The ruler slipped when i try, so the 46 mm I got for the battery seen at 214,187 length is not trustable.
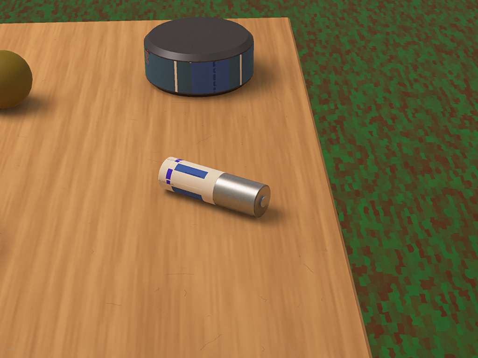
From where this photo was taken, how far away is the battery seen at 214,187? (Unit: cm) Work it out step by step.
True size ≈ 7.3 cm
Edges: (159, 169), (268, 203)
Size in the image = √((268 − 159)² + (203 − 169)²) = 114 px
Focal length ≈ 1020 px
Depth = focal length × true size / size in the image = 1020 × 7.3 / 114 = 65.3 cm
